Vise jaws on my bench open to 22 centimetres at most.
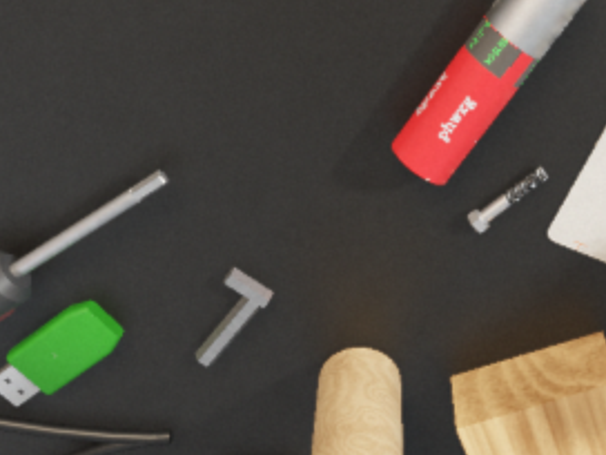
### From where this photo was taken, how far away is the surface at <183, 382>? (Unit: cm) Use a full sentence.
Relative to the camera, the surface at <183, 382> sits at a depth of 31.5 centimetres.

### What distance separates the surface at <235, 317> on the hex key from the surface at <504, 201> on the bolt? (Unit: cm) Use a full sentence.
As the crow flies, the surface at <235, 317> on the hex key to the surface at <504, 201> on the bolt is 9 centimetres.

